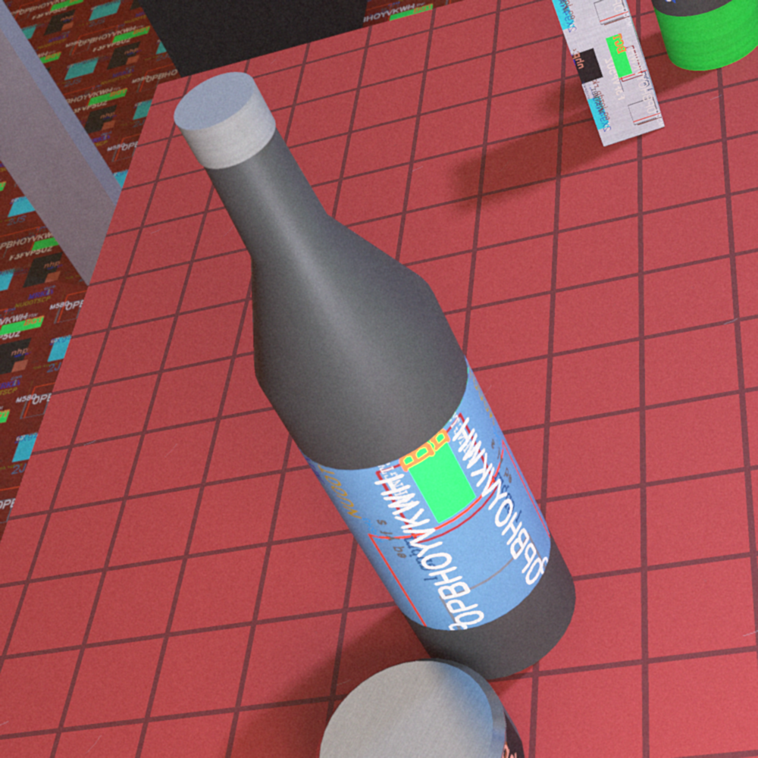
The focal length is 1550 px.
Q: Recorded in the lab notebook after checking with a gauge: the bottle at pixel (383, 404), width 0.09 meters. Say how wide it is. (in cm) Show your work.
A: True size ≈ 9.0 cm (given)
There's nothing to calculate: the width is 9.0 cm.
